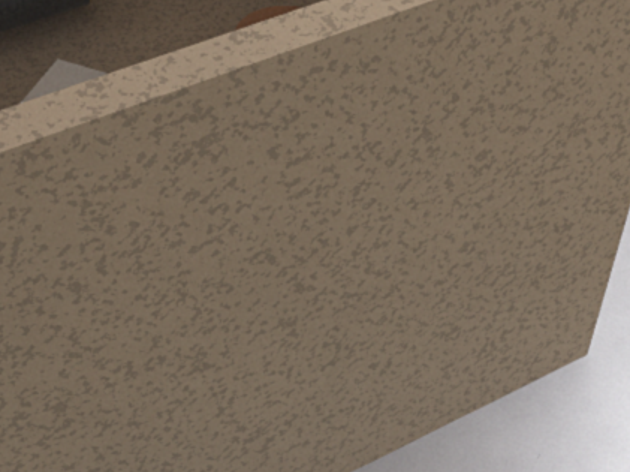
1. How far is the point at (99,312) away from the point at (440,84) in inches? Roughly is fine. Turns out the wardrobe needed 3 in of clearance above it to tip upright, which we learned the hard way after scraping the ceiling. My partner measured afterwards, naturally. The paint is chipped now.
4 in
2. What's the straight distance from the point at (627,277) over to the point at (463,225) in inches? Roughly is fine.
7 in
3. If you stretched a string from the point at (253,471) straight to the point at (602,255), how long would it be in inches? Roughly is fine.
6 in
